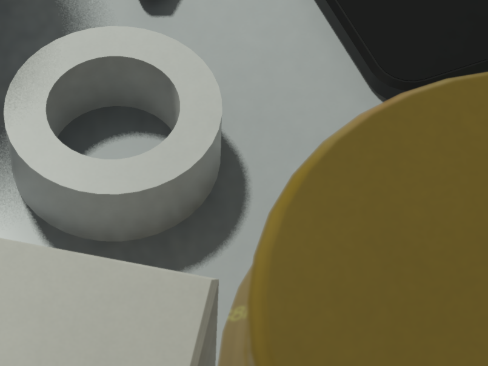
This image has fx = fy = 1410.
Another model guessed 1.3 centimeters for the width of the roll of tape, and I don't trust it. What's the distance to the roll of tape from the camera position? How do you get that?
Actual span ≈ 5.0 cm
Edges: (6, 133), (220, 133)
Span in the image = 220 - 6 = 214 px
Distance from the camera = focal length * actual span / span in the image = 1410 * 5.0 / 214 = 32.9 cm
